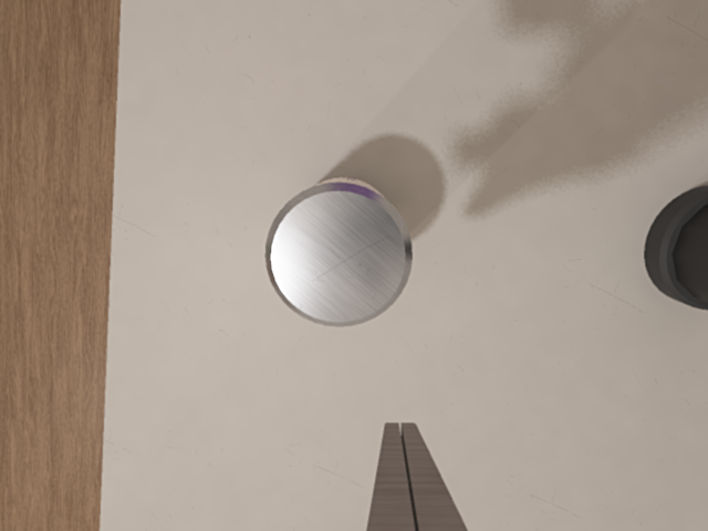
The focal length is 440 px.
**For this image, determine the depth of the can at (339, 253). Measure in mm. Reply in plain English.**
Measured from the camera, the can at (339, 253) is 215 mm away.

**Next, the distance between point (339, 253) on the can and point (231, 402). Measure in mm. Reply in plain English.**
Straight-line distance, point (339, 253) on the can to point (231, 402): 202 mm.

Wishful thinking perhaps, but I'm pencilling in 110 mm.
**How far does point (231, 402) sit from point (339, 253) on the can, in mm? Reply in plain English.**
Between point (339, 253) on the can and point (231, 402), the distance is 202 mm.

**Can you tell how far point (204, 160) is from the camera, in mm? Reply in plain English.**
The camera depth at point (204, 160) is 313 mm.

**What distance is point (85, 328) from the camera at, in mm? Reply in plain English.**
Along the camera's viewing axis, point (85, 328) is 1034 mm out.

